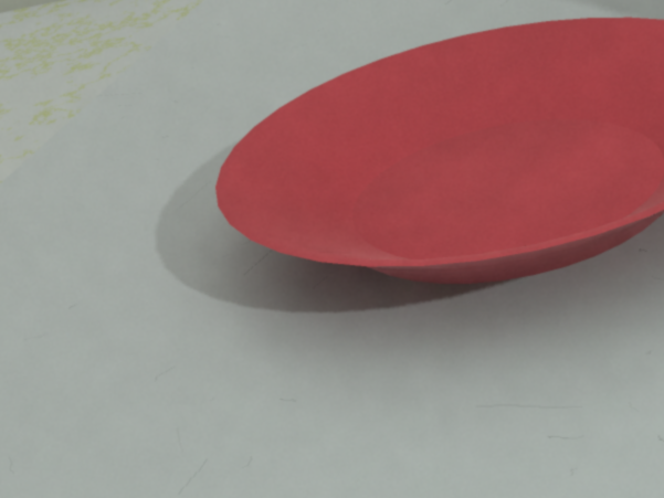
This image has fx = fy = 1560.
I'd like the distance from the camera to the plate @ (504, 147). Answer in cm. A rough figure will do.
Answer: 42 cm
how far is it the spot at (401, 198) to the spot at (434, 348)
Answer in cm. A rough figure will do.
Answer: 7 cm
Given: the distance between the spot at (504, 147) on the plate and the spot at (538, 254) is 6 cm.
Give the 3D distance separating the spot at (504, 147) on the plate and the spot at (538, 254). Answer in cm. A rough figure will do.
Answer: 6 cm
